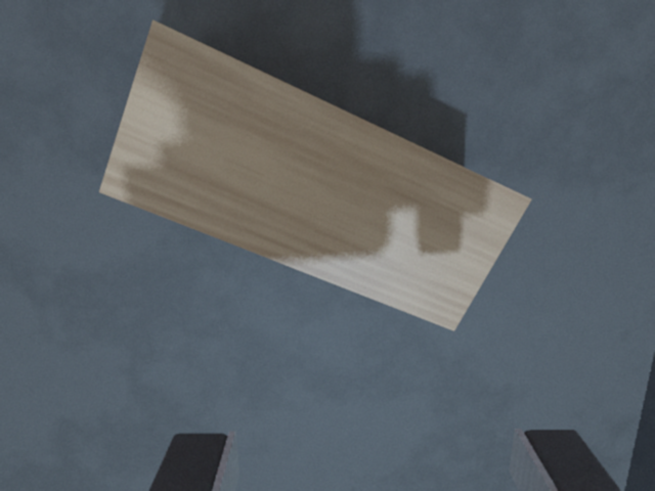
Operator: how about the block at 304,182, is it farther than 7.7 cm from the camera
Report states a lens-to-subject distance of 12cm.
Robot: yes
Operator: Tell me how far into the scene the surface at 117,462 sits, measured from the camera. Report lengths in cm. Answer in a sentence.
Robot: The camera is separated from the surface at 117,462 by 20.8 cm.
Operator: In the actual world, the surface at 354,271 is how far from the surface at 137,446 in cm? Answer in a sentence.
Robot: Between the surface at 354,271 and the surface at 137,446, the distance is 14.5 cm.
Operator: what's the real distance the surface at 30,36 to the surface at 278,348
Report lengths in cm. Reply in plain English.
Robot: Straight-line distance, the surface at 30,36 to the surface at 278,348: 14.2 cm.
